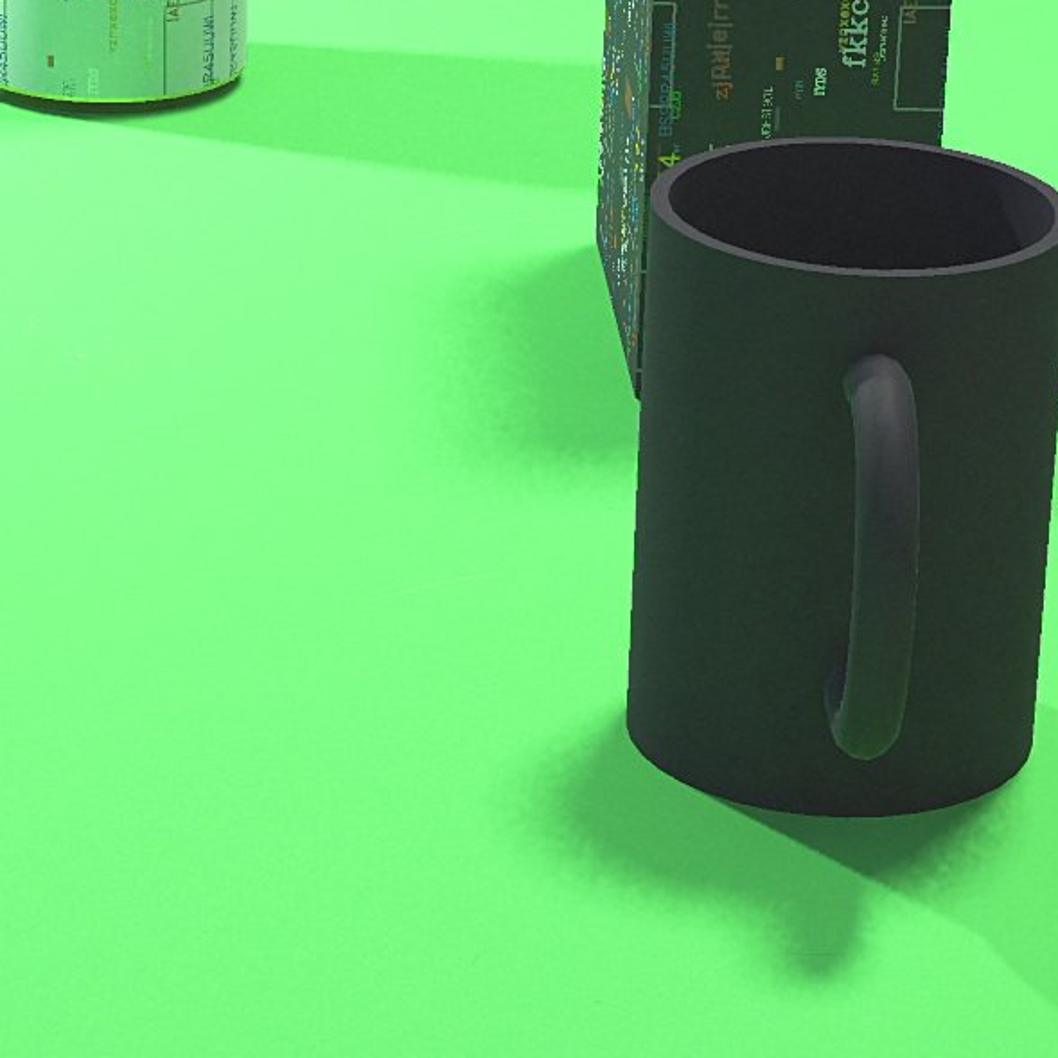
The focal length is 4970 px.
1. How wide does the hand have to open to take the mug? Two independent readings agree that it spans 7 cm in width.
7 cm
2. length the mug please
About 12 cm
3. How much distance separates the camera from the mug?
About 82 cm
